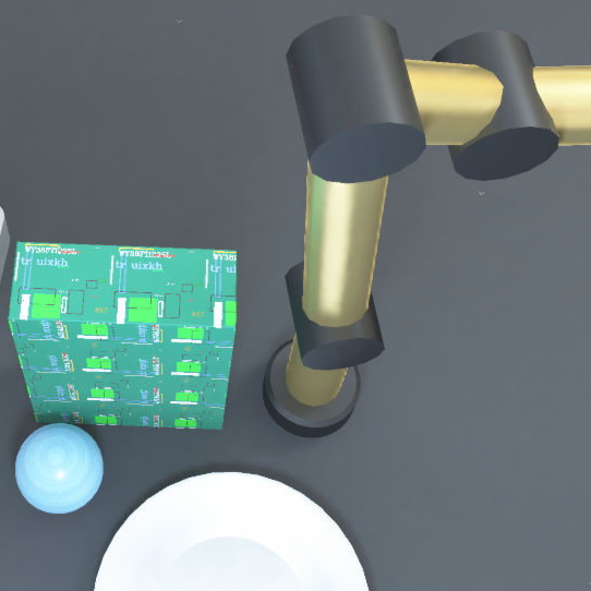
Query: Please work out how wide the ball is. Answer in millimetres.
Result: 65 mm
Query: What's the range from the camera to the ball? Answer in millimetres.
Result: 900 mm
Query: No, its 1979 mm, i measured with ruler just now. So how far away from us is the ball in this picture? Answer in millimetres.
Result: 1979 mm
